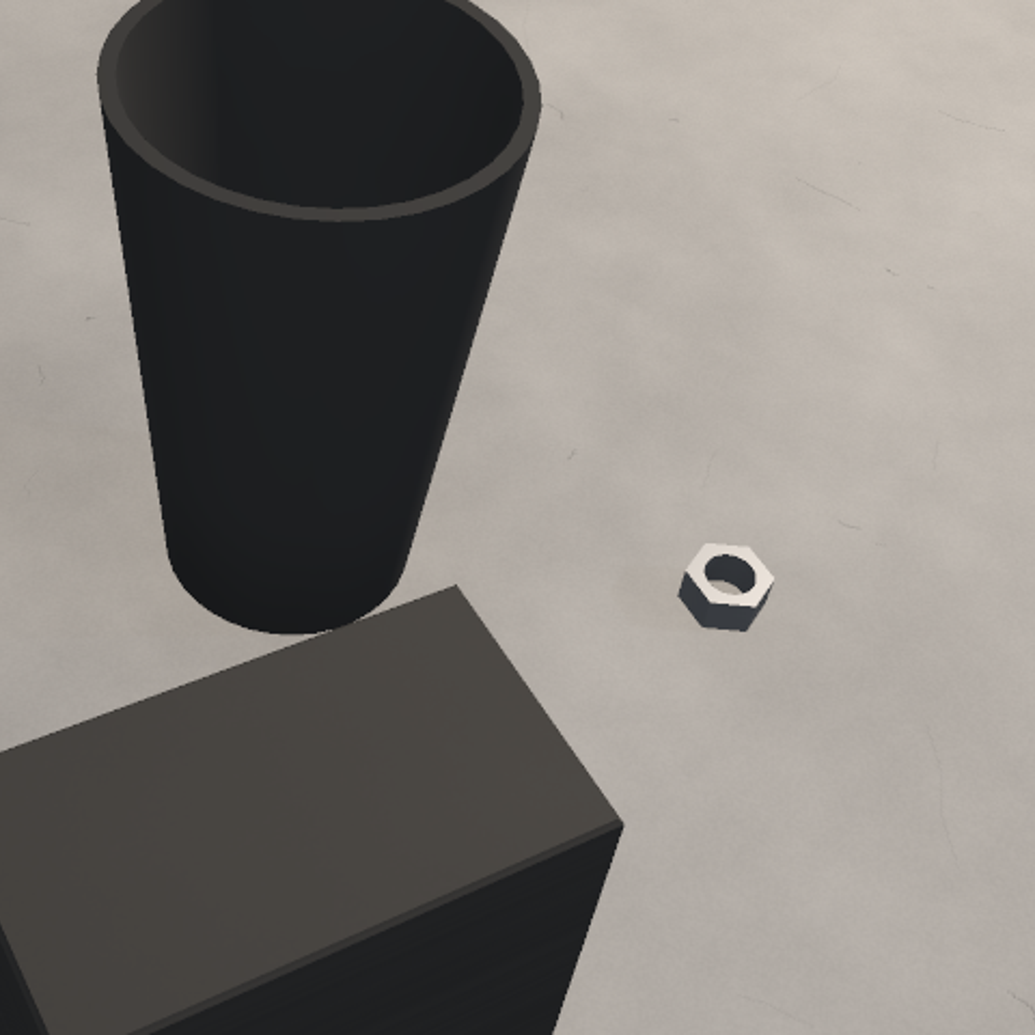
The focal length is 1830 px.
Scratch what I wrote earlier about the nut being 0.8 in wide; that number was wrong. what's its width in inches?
0.7 in
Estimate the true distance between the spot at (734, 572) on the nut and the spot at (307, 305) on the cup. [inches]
5.3 in
